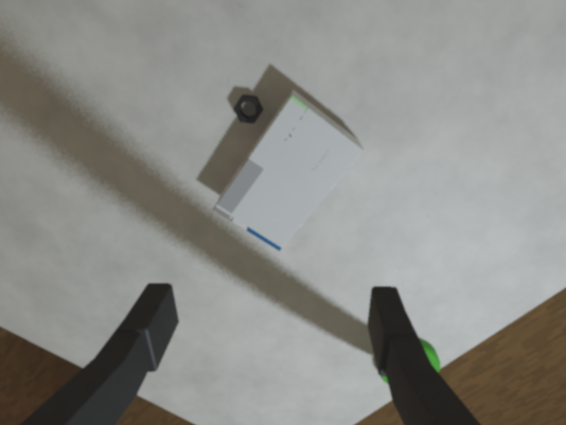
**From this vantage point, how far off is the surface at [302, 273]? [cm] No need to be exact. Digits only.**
46

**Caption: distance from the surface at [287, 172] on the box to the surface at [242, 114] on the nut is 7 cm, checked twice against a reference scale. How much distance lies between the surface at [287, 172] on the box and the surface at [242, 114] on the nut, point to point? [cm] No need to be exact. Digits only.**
7

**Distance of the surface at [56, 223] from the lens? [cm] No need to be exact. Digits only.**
41

